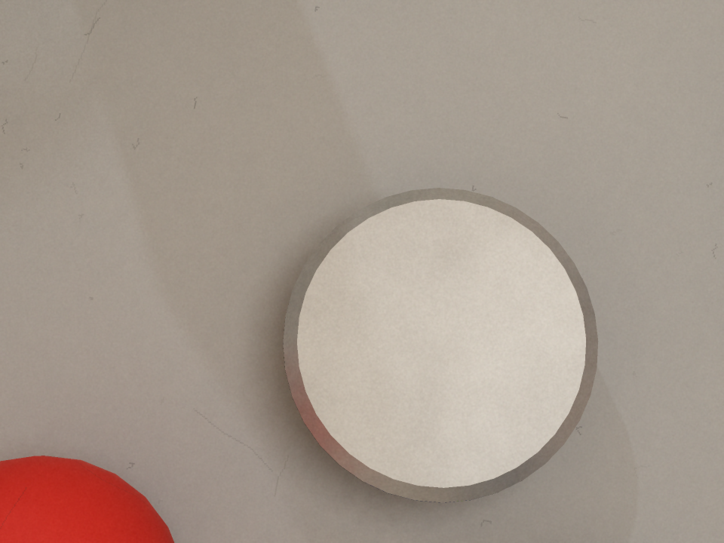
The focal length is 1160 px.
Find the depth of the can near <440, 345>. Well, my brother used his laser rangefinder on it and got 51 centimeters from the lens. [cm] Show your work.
Distance = 51.0 cm (from the question)
Answer: 51.0 cm
